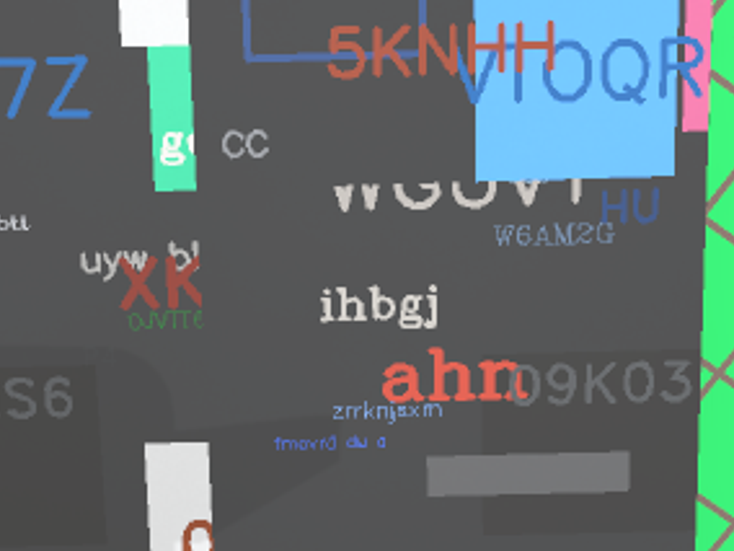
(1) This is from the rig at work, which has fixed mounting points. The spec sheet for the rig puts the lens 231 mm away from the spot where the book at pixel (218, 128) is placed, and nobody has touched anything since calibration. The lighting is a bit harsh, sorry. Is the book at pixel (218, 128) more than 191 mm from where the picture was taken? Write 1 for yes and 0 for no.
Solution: 1
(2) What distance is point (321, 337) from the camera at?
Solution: Around 244 mm
